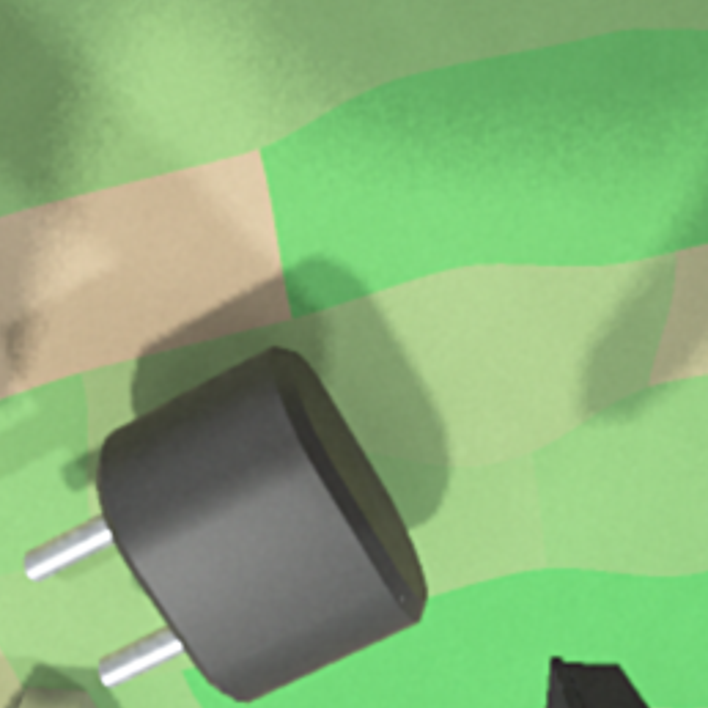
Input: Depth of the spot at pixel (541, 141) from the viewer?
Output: 13 cm.
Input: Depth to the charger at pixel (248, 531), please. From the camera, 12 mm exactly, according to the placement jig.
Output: Roughly 12 cm. The 12 mm figure must have the wrong number or unit.
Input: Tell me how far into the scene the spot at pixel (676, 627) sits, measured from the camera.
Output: 16 cm.
